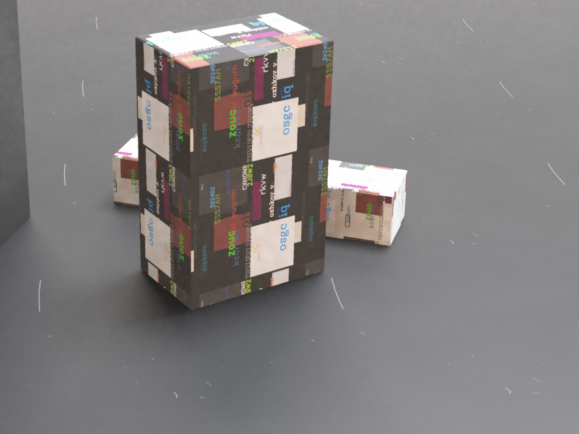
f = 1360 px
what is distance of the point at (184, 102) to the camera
31.3 inches
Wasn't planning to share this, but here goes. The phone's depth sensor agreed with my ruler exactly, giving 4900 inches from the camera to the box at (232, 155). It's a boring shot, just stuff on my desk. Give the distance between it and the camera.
About 32.4 inches, going by the photo. Is 4900 inches a typo?
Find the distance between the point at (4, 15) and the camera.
34.7 inches
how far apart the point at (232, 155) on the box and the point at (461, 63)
20.4 inches
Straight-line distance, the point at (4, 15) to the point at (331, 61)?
8.5 inches
